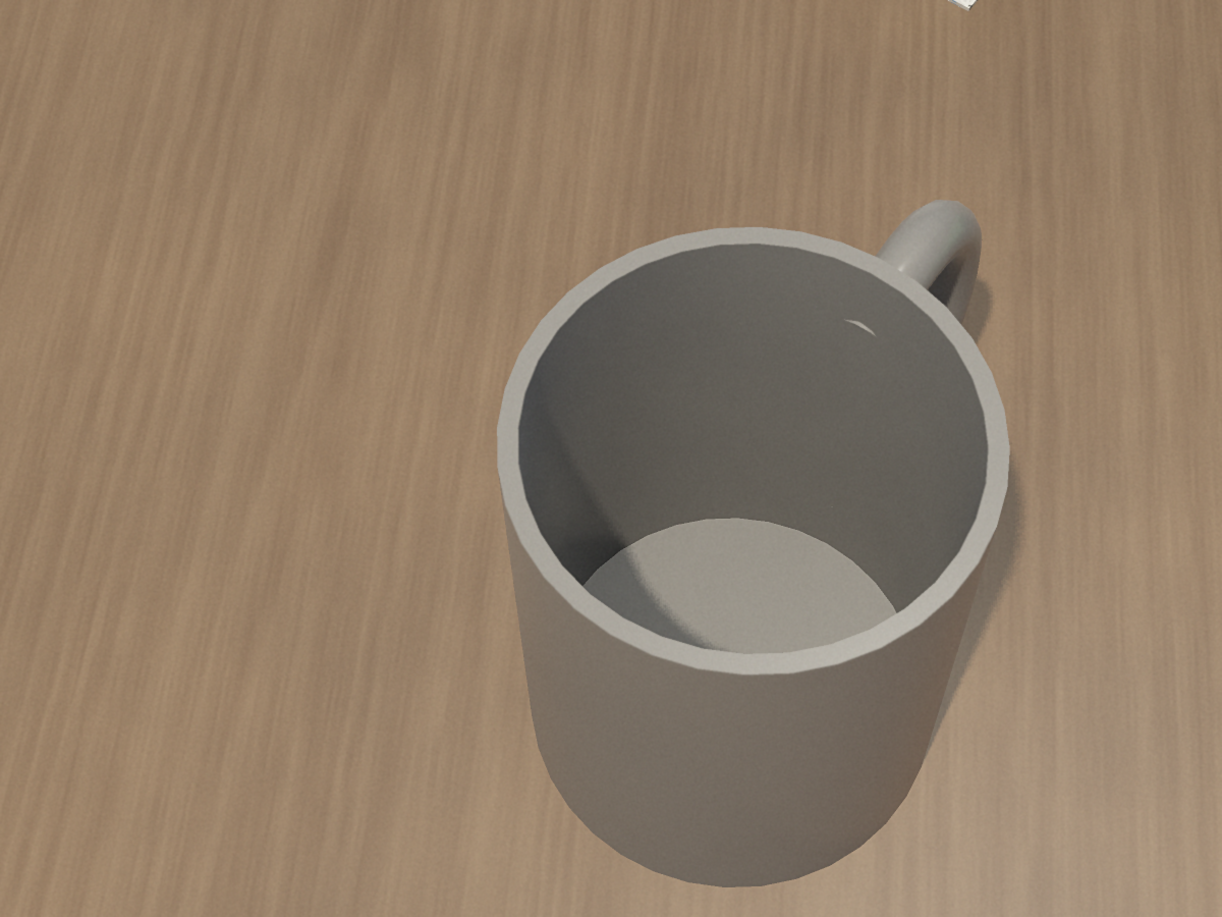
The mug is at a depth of 39 cm.
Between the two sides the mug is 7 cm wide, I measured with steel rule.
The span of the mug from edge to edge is 7 cm.
